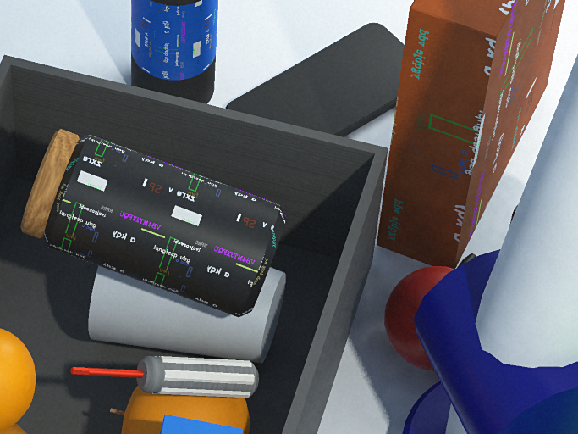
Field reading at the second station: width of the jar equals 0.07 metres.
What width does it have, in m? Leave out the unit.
0.07
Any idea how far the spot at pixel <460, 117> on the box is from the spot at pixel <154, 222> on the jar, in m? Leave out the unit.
0.2
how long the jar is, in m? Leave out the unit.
0.15
